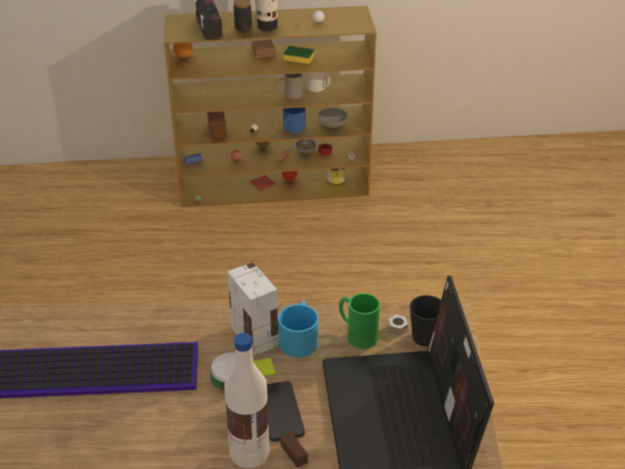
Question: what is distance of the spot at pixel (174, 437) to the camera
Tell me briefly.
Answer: Depth: 6.3 feet.

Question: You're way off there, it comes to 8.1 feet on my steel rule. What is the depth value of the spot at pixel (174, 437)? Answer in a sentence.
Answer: The stated value is 8.1 feet.

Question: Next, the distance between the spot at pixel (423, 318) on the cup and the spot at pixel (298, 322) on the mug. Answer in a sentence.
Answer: I get 1.2 feet.

